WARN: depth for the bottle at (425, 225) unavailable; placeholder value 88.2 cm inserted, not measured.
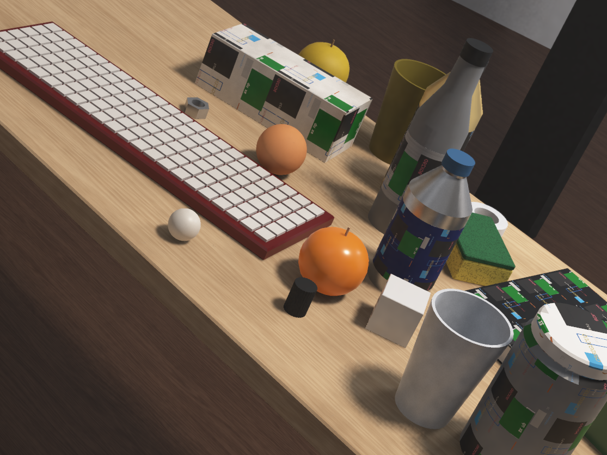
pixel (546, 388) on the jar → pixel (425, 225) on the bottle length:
25.3 cm
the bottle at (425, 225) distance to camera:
110.4 cm
